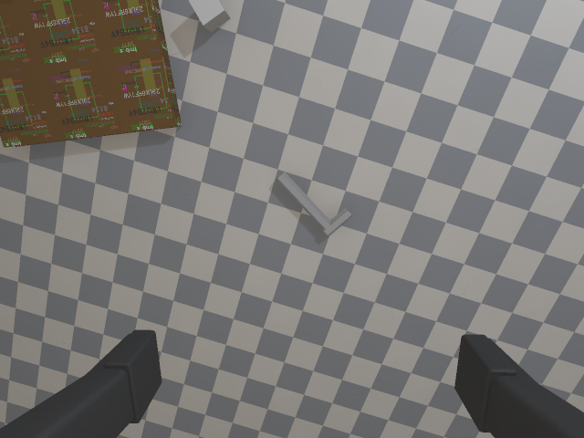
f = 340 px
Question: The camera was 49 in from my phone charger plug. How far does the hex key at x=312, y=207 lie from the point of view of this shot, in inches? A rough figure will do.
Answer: 11 in.

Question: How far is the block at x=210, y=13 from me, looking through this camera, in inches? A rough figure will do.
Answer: 9 in.

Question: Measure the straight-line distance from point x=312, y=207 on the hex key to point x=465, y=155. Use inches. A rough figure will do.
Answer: 5 in.

